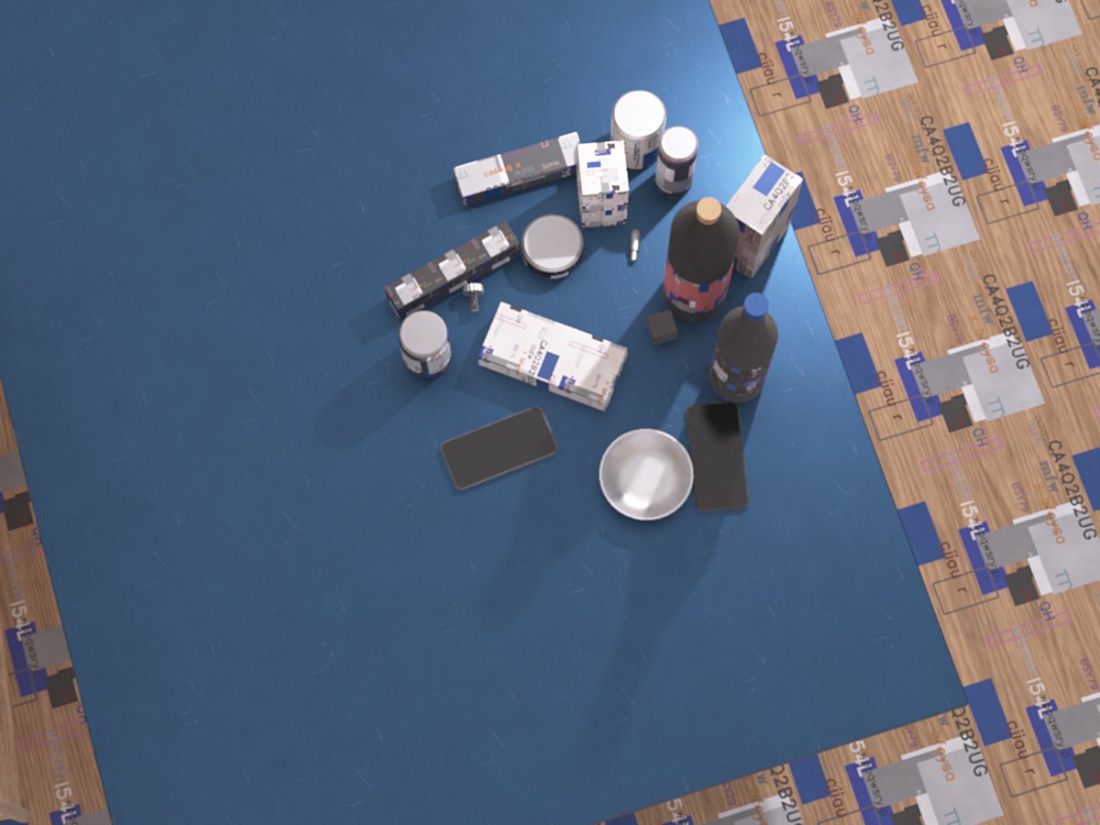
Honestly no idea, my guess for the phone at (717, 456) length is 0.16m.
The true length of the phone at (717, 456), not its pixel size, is 0.15m.
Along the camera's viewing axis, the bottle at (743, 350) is 2.64m out.
